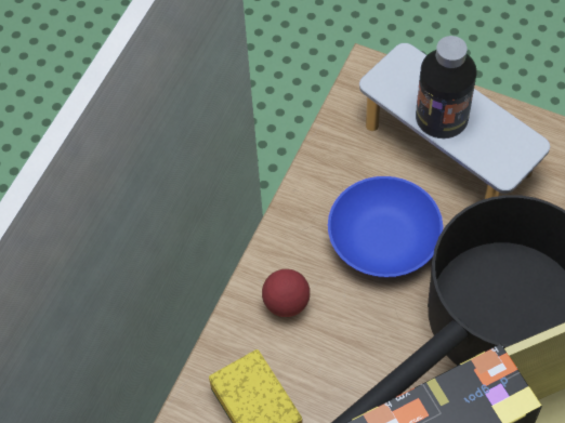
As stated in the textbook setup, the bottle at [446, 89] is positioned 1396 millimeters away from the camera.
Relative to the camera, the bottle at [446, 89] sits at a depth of 1396 millimeters.
